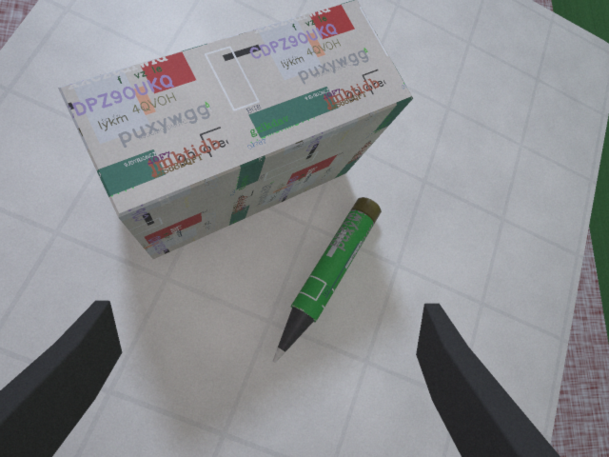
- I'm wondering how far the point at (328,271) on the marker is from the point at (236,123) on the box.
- 9.4 cm
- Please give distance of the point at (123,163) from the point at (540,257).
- 23.8 cm
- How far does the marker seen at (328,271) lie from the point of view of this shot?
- 20.4 cm
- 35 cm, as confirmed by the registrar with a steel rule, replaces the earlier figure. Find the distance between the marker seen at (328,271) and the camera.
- 35 cm
